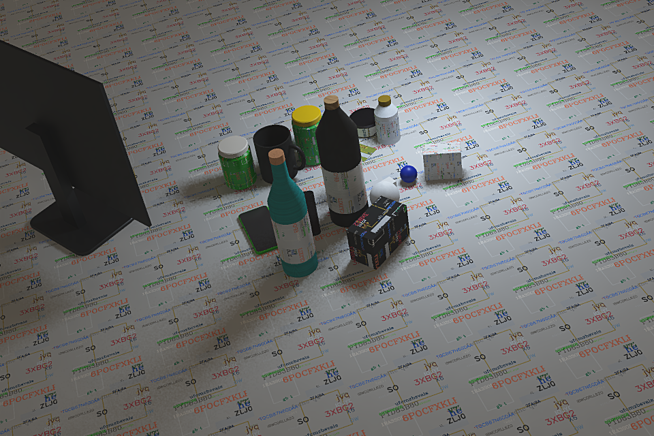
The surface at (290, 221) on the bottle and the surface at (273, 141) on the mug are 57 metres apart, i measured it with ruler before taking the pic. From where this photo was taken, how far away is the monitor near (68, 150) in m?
2.05 metres

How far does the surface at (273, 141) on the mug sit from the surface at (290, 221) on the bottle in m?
About 0.42 metres, going by the photo. Is 57 metres a typo?

